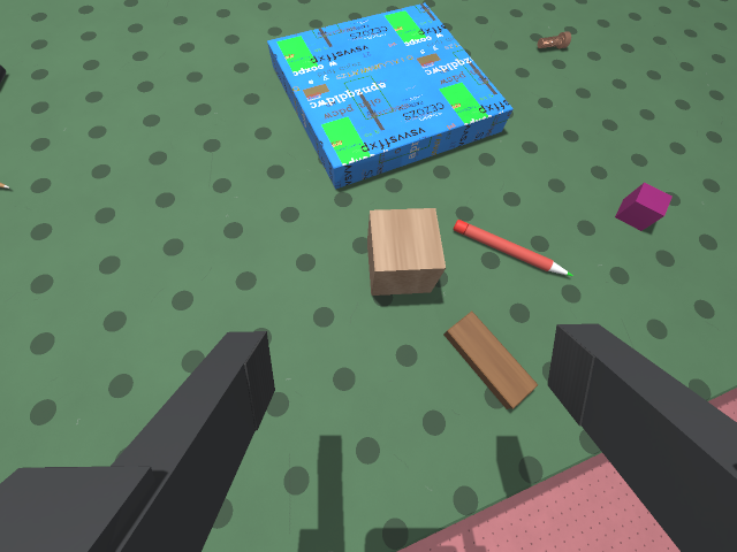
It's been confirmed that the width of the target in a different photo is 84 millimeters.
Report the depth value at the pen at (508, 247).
about 275 millimeters

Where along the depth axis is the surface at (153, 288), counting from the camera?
about 258 millimeters

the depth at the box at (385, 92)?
about 311 millimeters

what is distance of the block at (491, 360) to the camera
about 235 millimeters

